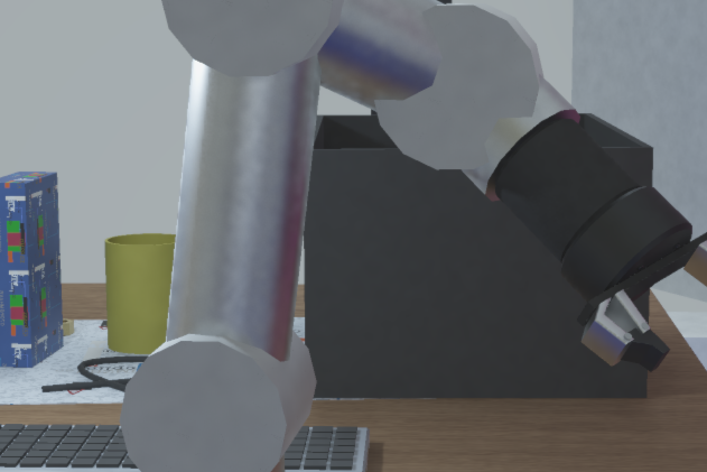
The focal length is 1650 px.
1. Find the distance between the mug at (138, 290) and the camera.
~1630 mm
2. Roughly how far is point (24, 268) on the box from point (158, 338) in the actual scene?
~157 mm
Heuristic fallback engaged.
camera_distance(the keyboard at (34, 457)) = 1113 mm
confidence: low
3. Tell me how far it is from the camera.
~1216 mm
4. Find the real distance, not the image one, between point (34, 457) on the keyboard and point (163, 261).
~440 mm
